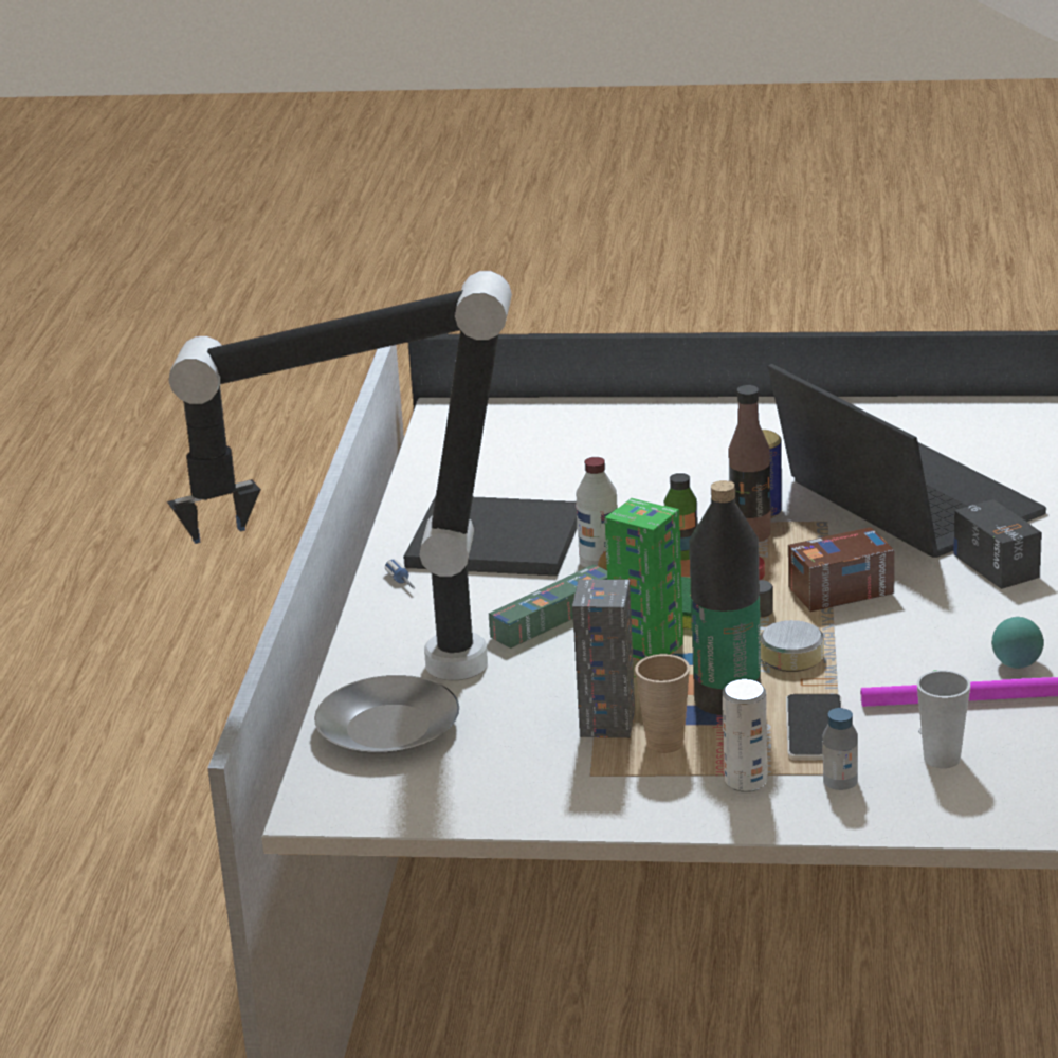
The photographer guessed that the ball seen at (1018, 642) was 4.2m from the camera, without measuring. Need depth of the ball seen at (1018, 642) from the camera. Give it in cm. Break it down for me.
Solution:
Actual size ≈ 6.7 cm
Endpoints: (999, 624), (1036, 660)
Apparent size = √((1036 − 999)² + (660 − 624)²) = 52 px
Focal length ≈ 2590 px
Distance from the camera = focal length × actual size / apparent size = 2590 × 6.7 / 52 = 333.7 cm
